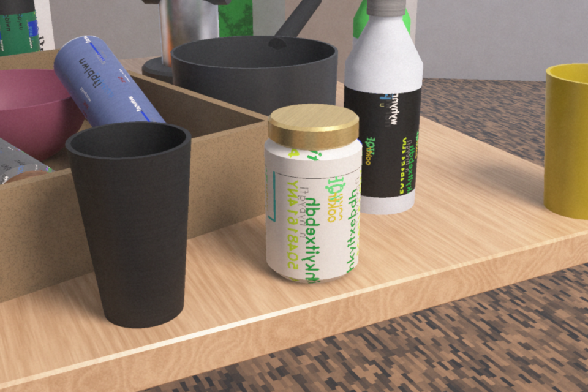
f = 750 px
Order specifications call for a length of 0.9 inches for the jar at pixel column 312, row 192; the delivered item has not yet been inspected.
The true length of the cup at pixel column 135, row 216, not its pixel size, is 5 inches.
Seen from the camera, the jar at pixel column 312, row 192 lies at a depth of 18.5 inches.
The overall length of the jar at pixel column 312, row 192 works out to 4.7 inches.
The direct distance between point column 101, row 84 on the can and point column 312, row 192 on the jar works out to 10.1 inches.
